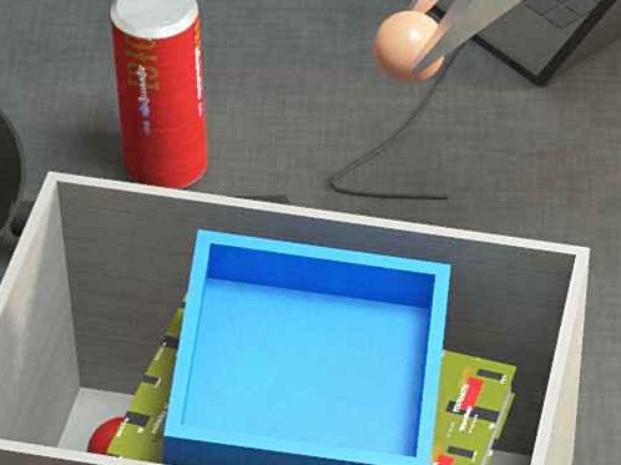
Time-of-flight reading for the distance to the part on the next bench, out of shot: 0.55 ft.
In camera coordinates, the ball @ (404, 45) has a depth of 4.9 ft.
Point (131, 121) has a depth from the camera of 5.5 ft.
